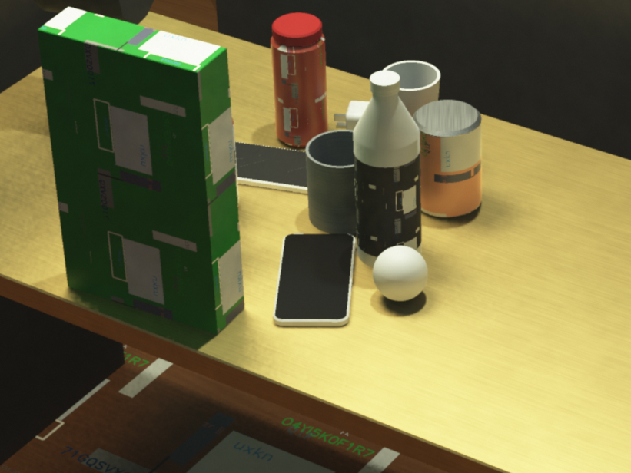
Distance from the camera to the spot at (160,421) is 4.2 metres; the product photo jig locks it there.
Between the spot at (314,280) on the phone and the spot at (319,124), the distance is 0.4 metres.
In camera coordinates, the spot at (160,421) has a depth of 4.2 metres.
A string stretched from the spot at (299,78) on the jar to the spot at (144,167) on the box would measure 0.5 metres.
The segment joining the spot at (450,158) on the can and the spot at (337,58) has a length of 0.8 metres.
